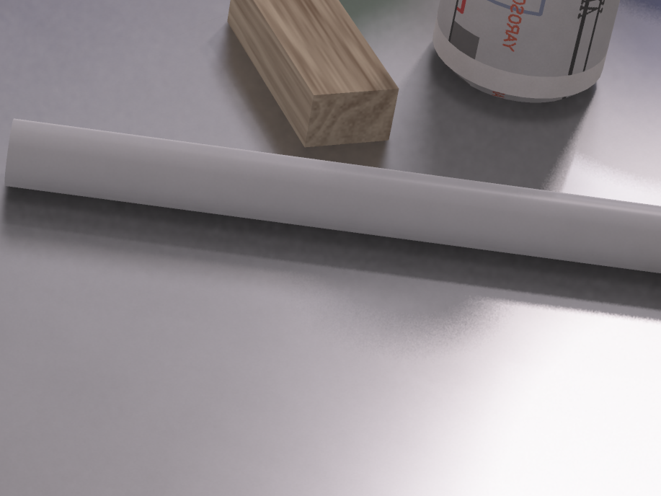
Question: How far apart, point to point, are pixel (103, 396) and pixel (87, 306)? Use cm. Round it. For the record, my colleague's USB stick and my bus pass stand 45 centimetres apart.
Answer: Approximately 5 centimetres

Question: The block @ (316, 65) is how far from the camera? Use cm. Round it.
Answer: Approximately 104 centimetres

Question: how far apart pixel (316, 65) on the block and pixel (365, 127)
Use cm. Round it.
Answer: Approximately 3 centimetres

